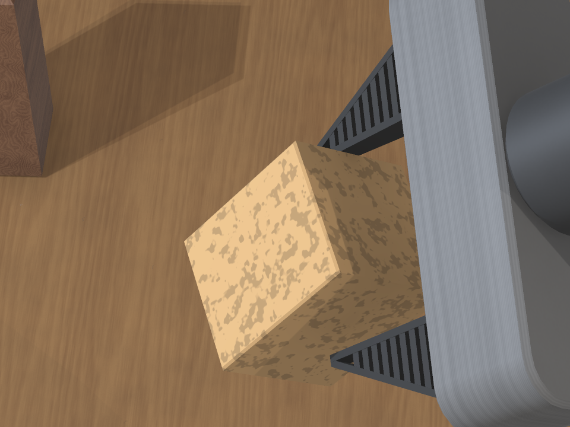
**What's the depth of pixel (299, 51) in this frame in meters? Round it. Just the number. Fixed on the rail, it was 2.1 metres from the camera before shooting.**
2.1

